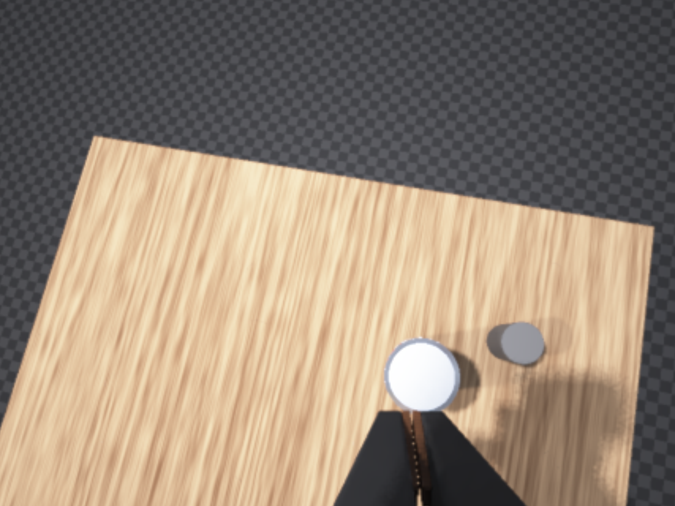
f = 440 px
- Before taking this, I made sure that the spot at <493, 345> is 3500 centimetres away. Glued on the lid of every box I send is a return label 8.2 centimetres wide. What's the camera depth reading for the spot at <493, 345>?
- I think there's been a mix-up: it looks like 38.8 centimetres, not 3500 centimetres.
